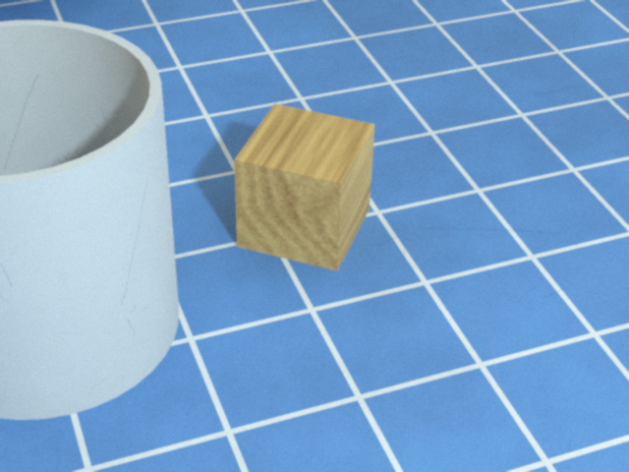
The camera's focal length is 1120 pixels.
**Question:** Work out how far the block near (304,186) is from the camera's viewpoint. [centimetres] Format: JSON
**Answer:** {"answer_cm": 34.5}

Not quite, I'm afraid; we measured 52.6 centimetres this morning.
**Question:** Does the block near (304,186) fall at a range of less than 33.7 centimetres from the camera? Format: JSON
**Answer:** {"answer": false}

